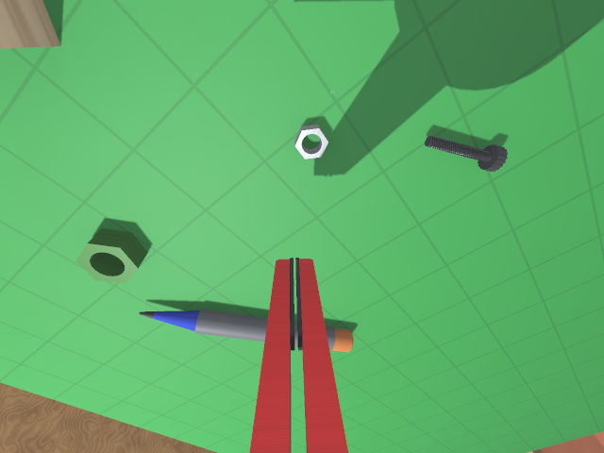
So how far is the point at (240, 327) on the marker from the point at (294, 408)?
15.3 cm
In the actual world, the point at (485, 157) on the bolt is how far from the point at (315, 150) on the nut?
7.9 cm
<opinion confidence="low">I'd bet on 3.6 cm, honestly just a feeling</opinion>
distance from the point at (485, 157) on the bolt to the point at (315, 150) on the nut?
7.9 cm
